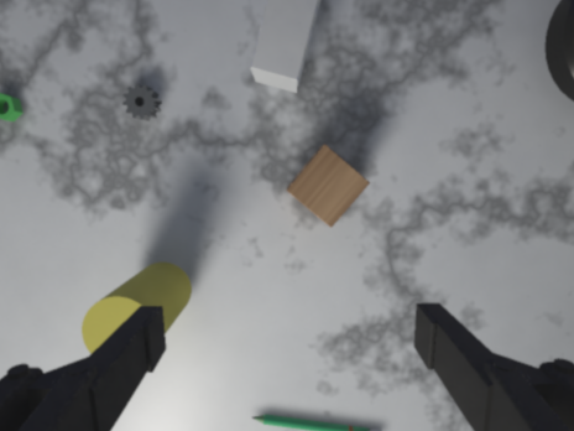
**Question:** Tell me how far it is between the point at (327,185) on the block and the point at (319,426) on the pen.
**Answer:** 0.186 m

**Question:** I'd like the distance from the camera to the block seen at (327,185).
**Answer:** 0.226 m

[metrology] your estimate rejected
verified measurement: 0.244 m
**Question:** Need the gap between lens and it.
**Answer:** 0.244 m

